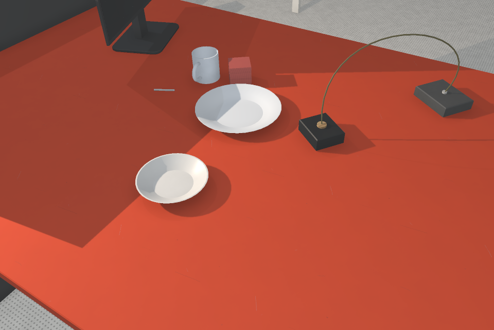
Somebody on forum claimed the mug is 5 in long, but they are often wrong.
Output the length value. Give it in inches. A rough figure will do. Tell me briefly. Maybe 4 in.
